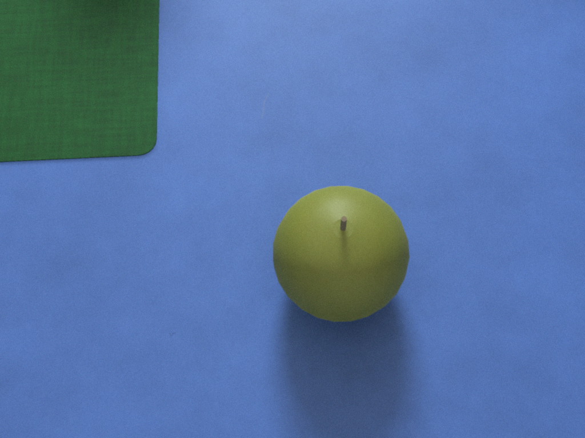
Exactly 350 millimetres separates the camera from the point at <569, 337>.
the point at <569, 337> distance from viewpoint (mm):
350
